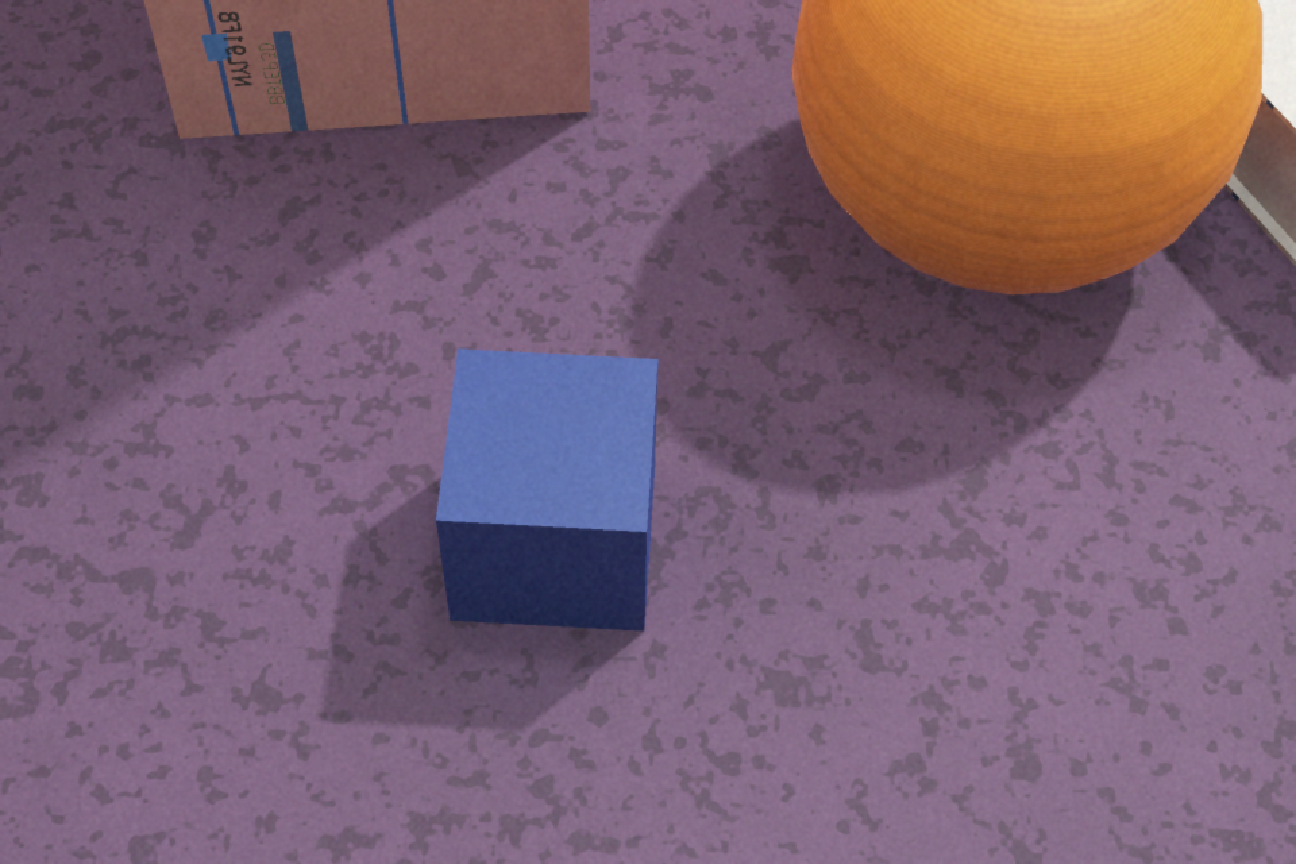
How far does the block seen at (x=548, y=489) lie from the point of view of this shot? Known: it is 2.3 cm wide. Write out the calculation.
Real size ≈ 2.3 cm (given)
Opposite edges: (441, 483), (652, 495)
Apparent size = √((652 - 441)² + (495 - 483)²) = 211 px
Focal length ≈ 2120 px
Depth = focal length · real size / apparent size = 2120 · 2.3 / 211 = 23.1 cm
